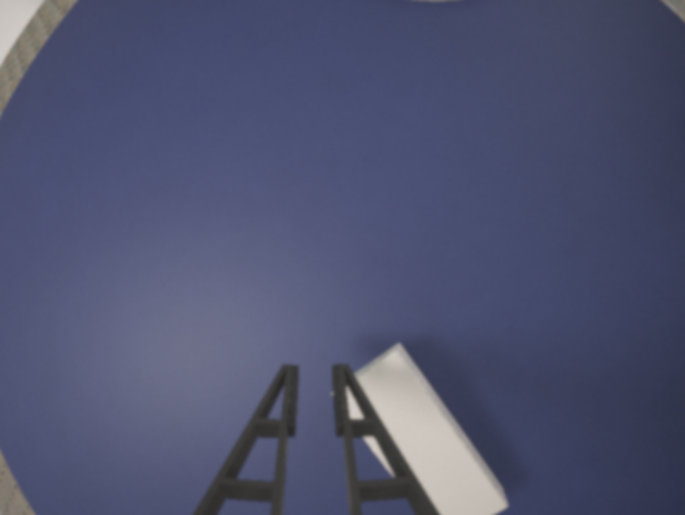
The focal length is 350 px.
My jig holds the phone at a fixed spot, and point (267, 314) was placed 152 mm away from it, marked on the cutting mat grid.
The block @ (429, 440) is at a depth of 117 mm.
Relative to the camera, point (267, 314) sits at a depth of 152 mm.
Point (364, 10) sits 155 mm from the camera.
